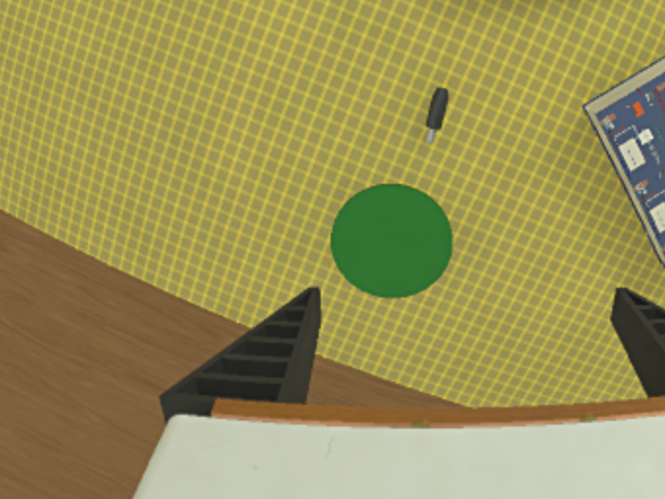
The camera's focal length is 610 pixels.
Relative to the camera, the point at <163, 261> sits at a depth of 496 mm.
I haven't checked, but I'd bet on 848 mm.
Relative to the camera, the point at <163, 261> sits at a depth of 496 mm.
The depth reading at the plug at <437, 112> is 410 mm.
